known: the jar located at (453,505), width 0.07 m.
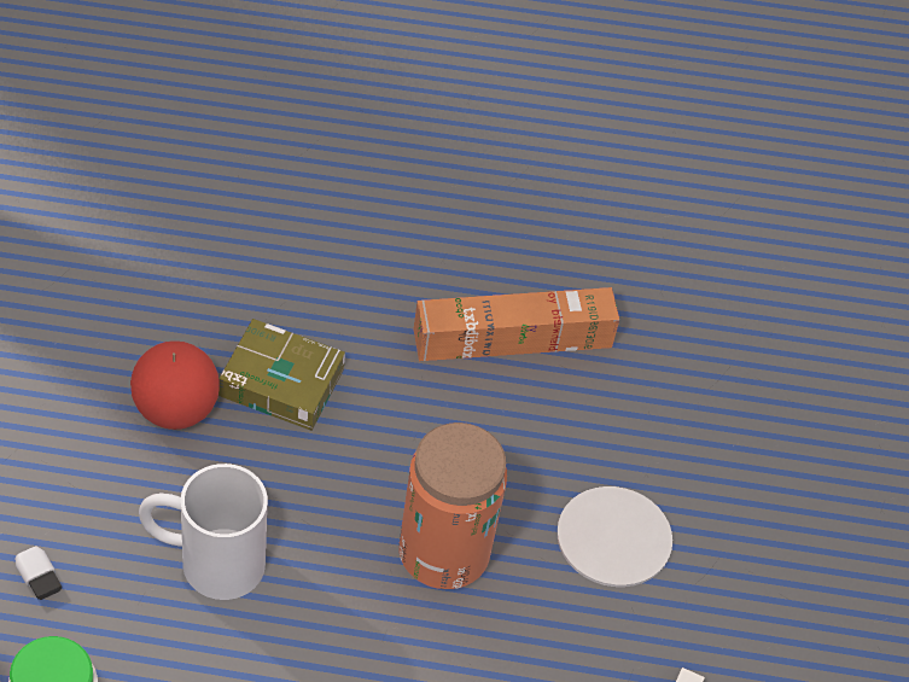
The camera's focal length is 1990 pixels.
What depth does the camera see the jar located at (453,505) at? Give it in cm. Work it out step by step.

True span ≈ 7.0 cm (from the question)
Opposite edges: (406, 498), (499, 513)
Span in pixels = √((499 − 406)² + (513 − 498)²) = 94 px
Depth = focal length × true span / span in pixels = 1990 × 7.0 / 94 = 148.2 cm
